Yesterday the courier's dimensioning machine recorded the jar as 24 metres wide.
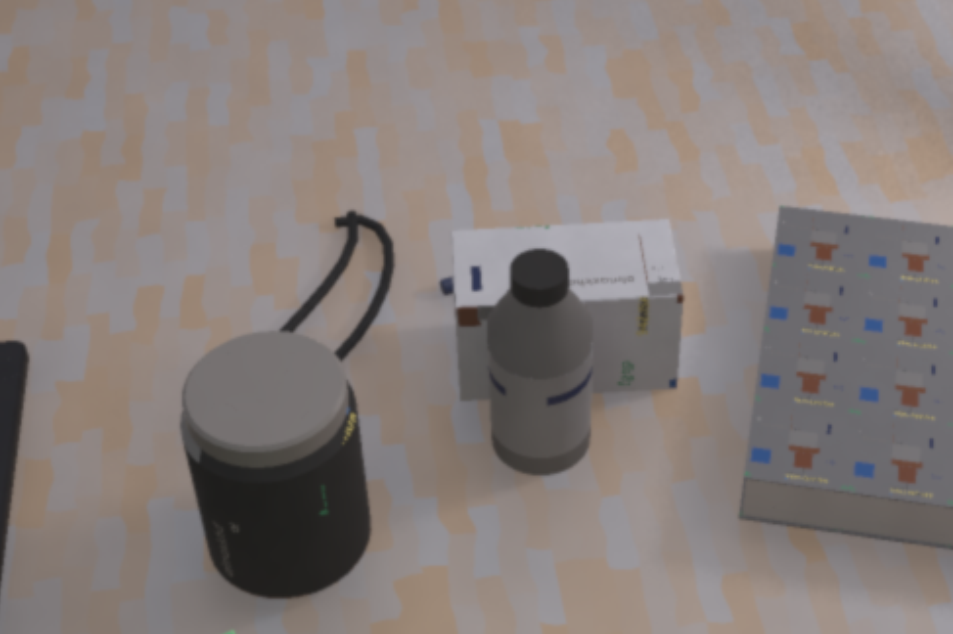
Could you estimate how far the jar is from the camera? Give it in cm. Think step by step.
24 metres can't be right, so I'll go by the picture.
Physical size ~ 8.1 cm
Endpoints: (194, 483), (360, 446)
Apparent size = sqrt((360 - 194)**2 + (483 - 446)**2) = 170 px
Focal length ~ 1670 px
Distance = focal length * physical size / apparent size = 1670 * 8.1 / 170 = 79.6 cm
